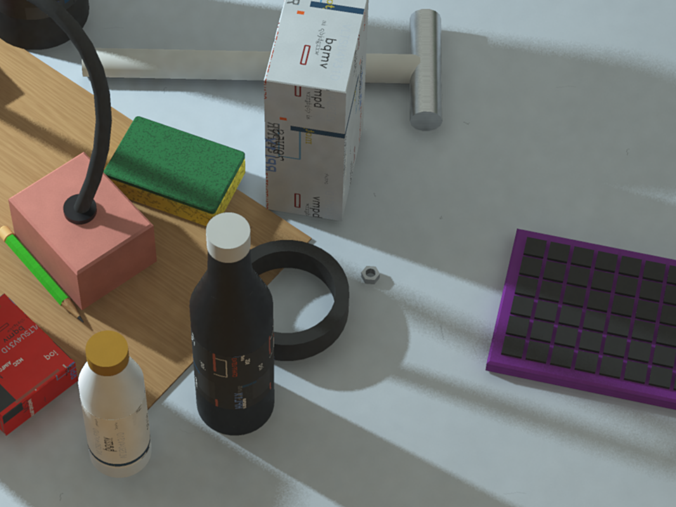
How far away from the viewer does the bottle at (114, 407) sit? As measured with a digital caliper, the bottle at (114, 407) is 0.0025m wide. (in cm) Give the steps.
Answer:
0.0025m can't be right, so I'll go by the picture.
Actual size ≈ 4.6 cm
Endpoints: (82, 408), (146, 400)
Size in pixels = √((146 - 82)² + (408 - 400)²) = 64 px
Focal length ≈ 2190 px
Distance from the camera = focal length × actual size / size in pixels = 2190 × 4.6 / 64 = 157.4 cm
